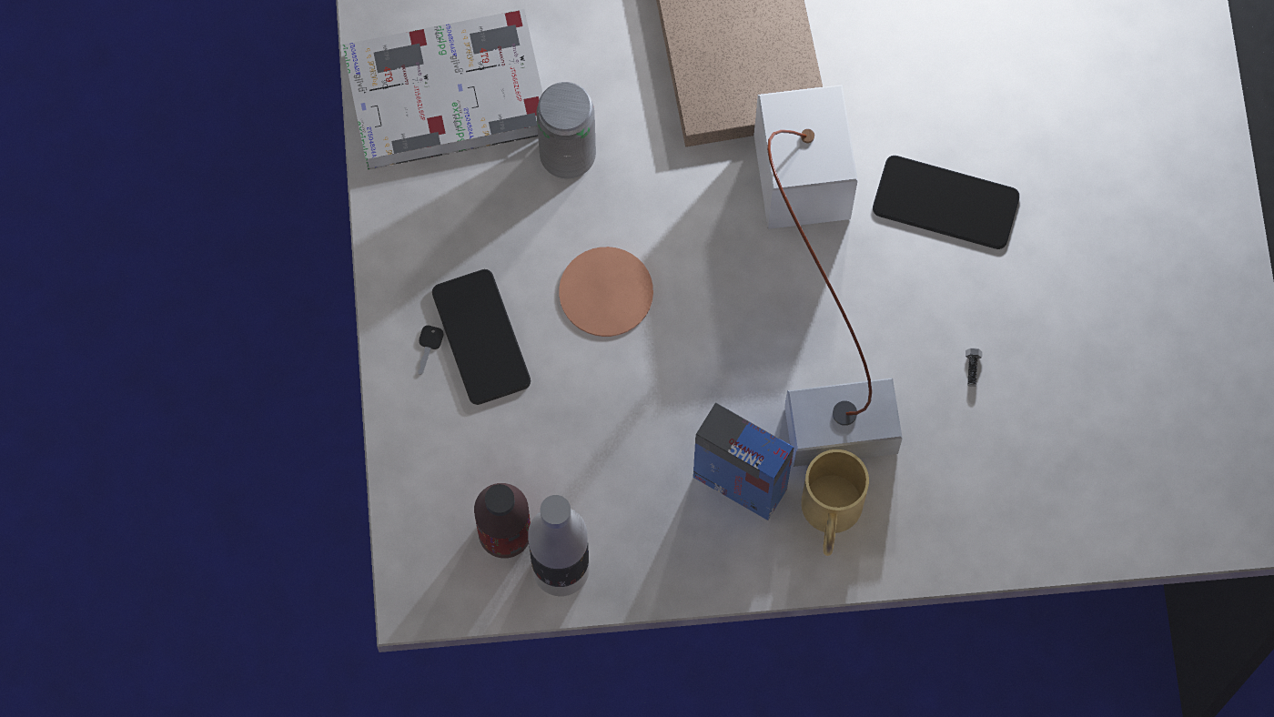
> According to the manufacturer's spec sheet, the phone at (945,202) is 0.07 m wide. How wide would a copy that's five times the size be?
0.35 m
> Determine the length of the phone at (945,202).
0.14 m
